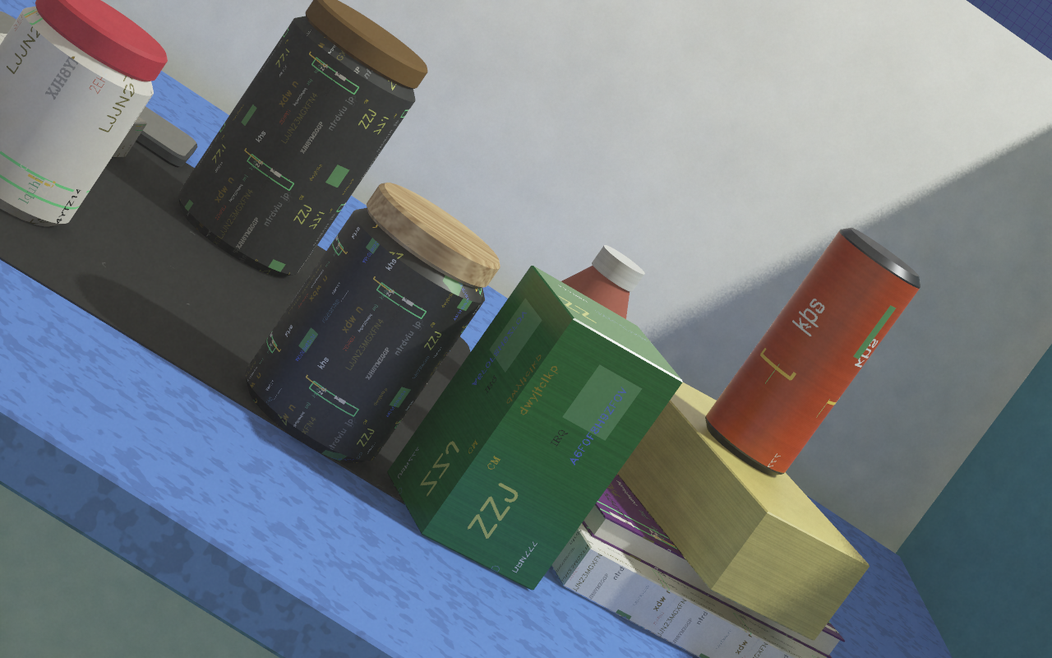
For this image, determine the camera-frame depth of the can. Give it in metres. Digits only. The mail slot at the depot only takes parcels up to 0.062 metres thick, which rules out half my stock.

1.4

